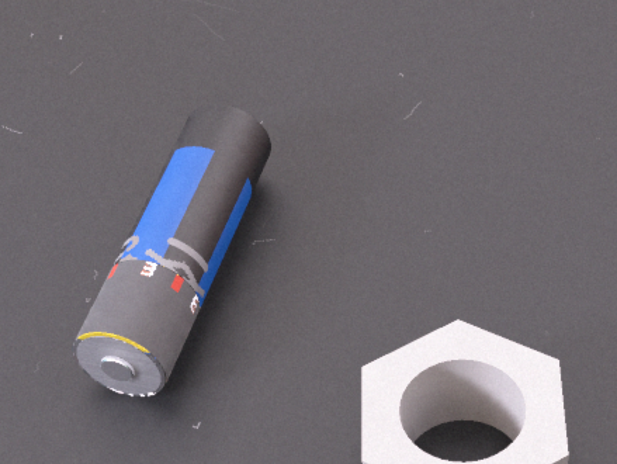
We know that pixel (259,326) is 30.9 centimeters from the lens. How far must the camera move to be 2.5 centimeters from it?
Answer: That would be 28.4 centimeters.
